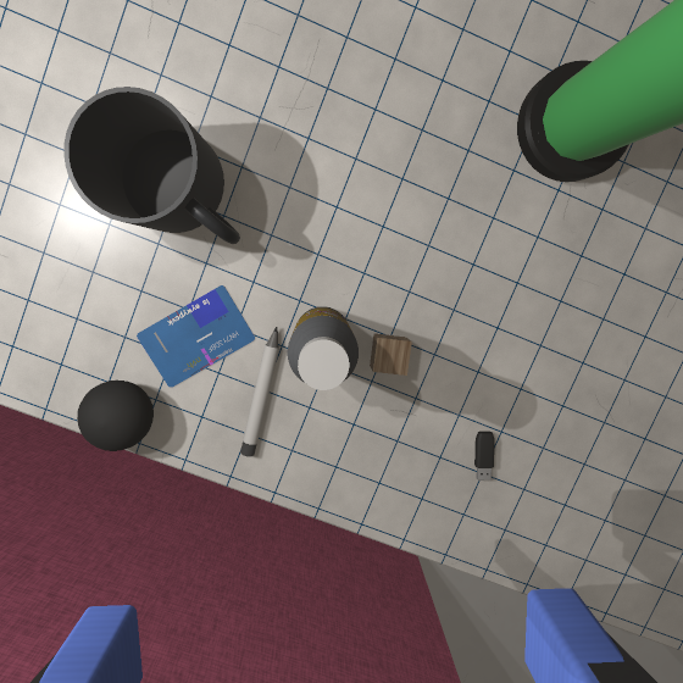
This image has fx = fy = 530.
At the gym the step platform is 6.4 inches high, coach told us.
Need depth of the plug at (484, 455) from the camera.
18.2 inches
